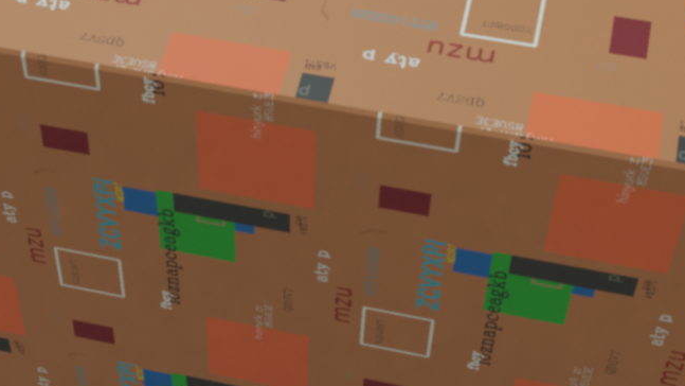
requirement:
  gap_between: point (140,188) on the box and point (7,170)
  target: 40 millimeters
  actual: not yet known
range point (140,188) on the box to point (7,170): 30 millimeters
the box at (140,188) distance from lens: 345 millimeters
